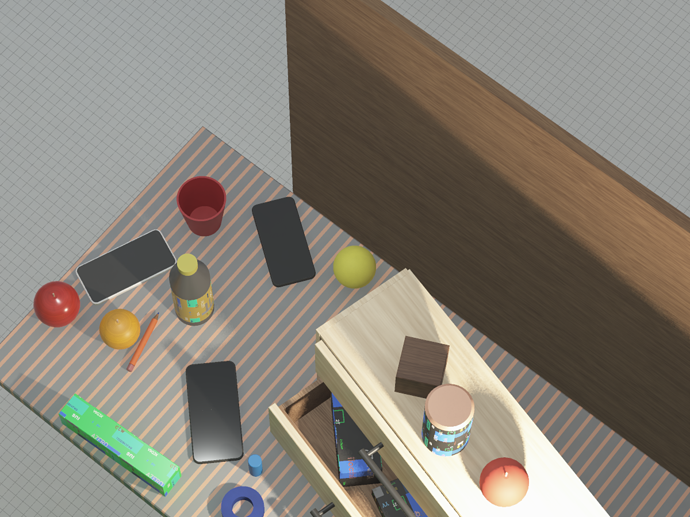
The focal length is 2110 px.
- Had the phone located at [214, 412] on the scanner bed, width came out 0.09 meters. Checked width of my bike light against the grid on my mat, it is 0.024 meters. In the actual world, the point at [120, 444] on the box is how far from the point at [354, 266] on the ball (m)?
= 0.53
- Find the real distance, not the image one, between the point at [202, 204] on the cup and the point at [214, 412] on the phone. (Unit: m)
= 0.41
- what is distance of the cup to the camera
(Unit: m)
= 3.91
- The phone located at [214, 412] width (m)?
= 0.09
